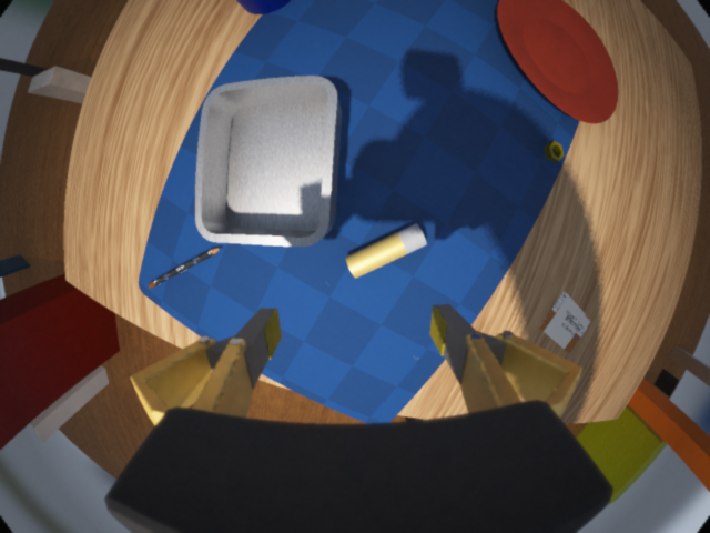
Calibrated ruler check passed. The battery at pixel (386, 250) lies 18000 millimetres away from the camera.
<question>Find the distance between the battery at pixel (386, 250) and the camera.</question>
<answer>It looks closer to 226 millimetres, so I'd double-check that 18000 millimetres.</answer>
